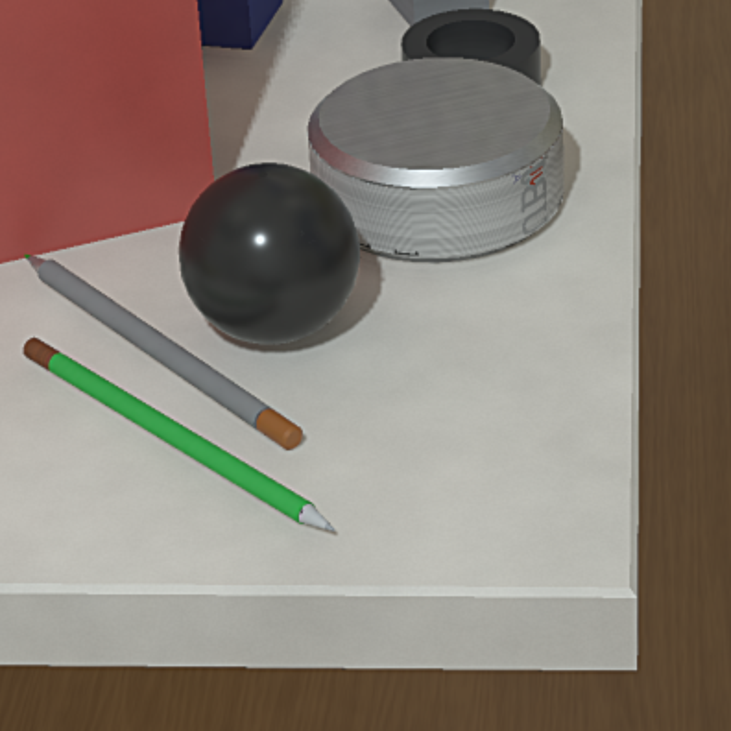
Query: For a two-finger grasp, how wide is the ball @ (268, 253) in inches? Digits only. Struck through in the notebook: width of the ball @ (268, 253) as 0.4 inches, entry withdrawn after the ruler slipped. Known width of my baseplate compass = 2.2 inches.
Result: 2.2
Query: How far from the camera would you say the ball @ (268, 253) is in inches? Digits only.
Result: 35.1
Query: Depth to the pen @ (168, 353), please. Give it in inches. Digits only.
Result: 36
